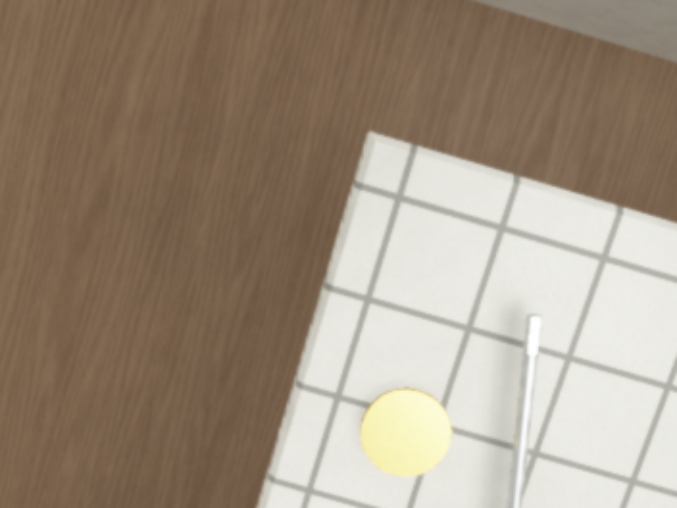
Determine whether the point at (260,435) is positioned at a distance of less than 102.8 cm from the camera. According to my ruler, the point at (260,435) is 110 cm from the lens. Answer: No
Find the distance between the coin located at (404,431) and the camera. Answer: About 26.4 cm
